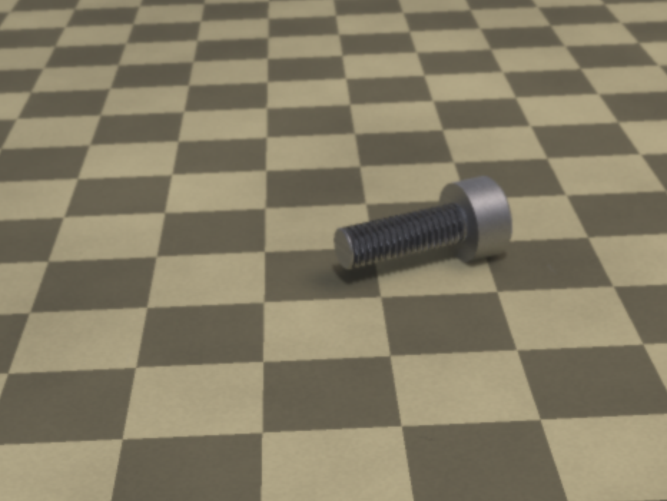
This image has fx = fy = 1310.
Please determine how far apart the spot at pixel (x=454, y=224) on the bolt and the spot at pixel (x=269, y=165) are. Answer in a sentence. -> My estimate is 7 centimetres.
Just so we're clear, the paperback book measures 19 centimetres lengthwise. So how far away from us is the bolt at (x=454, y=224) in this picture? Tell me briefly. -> About 24 centimetres.
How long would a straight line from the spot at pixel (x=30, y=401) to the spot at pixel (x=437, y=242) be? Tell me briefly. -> About 8 centimetres apart.
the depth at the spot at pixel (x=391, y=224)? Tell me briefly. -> Roughly 24 centimetres from the viewpoint.
